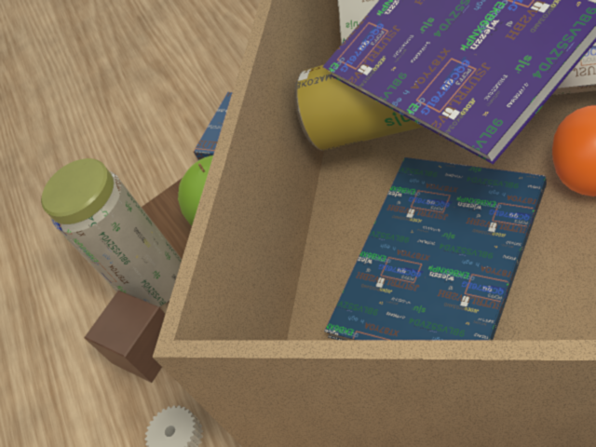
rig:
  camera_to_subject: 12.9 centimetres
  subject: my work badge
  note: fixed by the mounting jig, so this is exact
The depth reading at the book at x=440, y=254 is 64 centimetres.
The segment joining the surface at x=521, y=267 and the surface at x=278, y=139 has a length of 22.7 centimetres.
